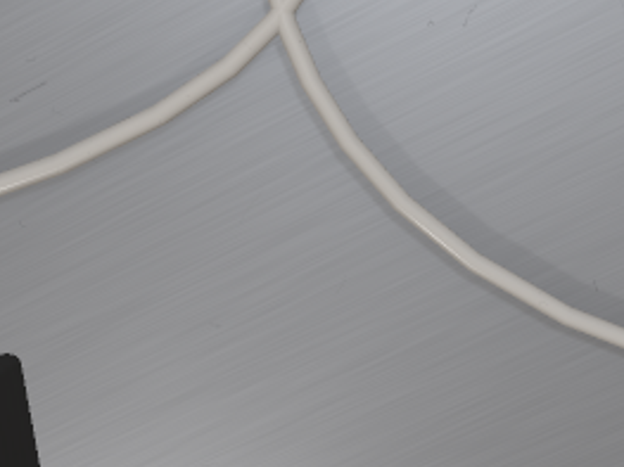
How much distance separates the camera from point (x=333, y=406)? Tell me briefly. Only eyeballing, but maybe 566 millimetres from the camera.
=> 254 millimetres from the camera.
